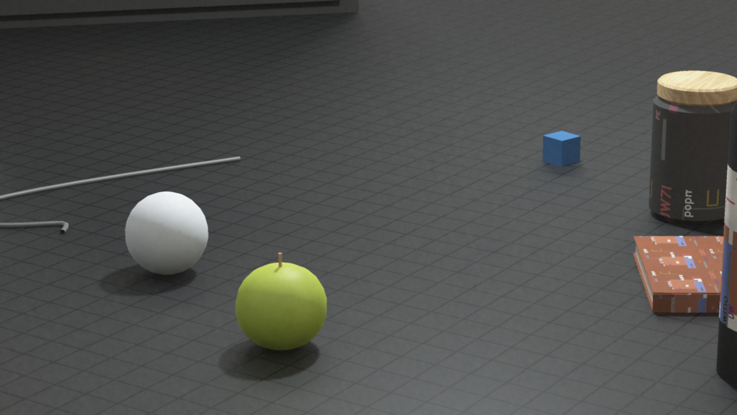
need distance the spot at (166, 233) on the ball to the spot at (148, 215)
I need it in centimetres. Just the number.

2

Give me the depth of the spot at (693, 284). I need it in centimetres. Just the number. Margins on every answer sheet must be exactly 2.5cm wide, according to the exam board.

137

